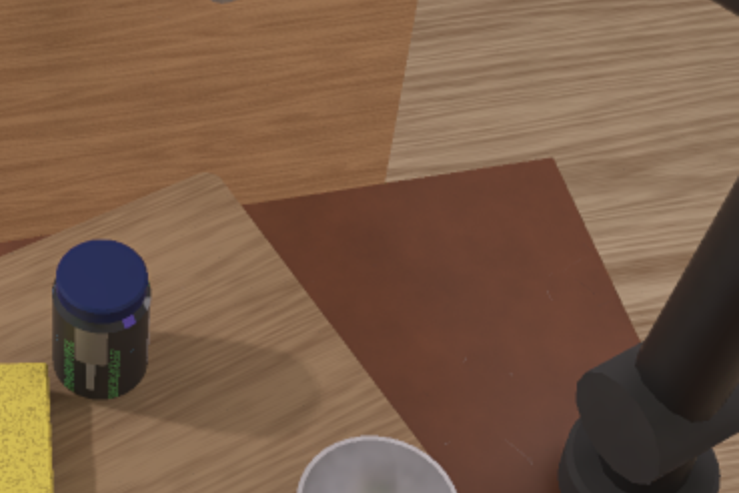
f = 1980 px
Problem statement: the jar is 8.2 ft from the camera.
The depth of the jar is 8.2 ft.
